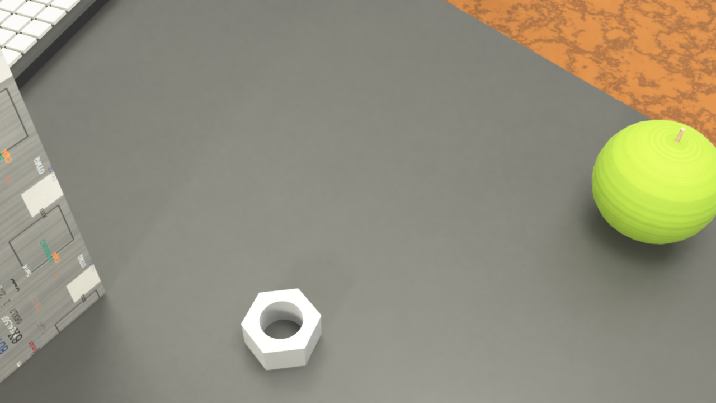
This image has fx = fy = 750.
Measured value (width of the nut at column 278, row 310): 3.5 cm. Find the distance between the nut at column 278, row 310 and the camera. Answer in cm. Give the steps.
True span = 3.5 cm (your figure)
Edge pixels: (243, 333), (320, 325)
Span in pixels = √((320 - 243)² + (333 - 325)²) = 77 px
Depth = focal length · true span / span in pixels = 750 · 3.5 / 77 = 34.1 cm
